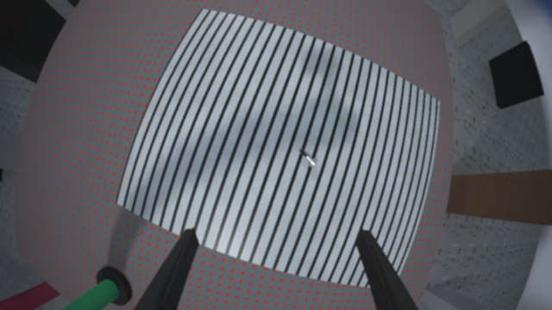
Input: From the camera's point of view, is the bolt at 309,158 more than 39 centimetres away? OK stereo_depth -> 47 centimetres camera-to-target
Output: Yes.
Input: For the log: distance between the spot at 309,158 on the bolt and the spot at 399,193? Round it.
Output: 27 centimetres.
